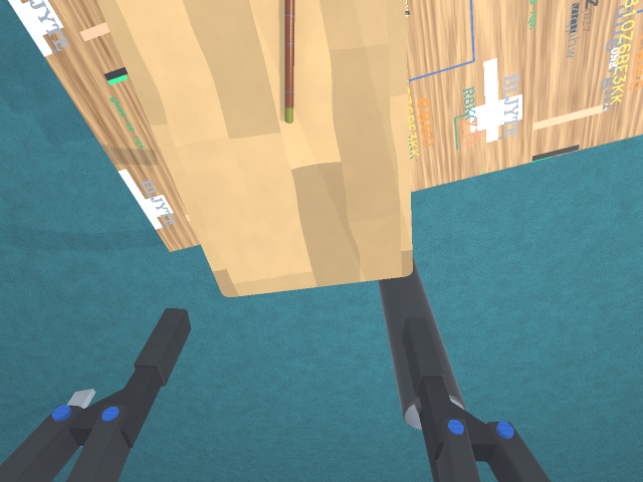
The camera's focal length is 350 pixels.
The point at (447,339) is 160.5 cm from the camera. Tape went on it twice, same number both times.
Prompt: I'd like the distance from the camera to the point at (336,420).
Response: ~198 cm.

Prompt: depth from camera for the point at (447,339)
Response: 160.5 cm.

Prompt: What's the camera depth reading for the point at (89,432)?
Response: ~10.7 cm.

